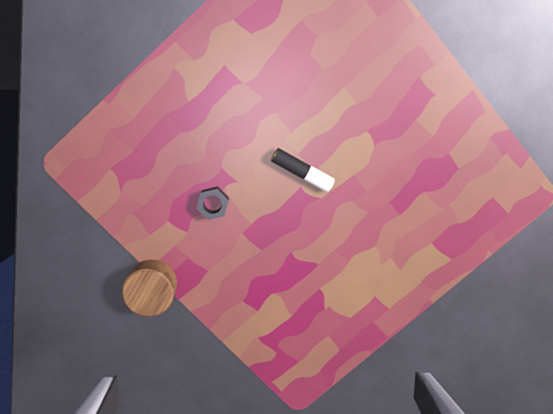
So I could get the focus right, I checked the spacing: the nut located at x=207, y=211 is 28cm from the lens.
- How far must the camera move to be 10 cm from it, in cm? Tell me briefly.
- That comes to 18 cm.
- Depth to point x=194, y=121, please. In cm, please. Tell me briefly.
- The z-distance from the camera to point x=194, y=121 is 27.5 cm.
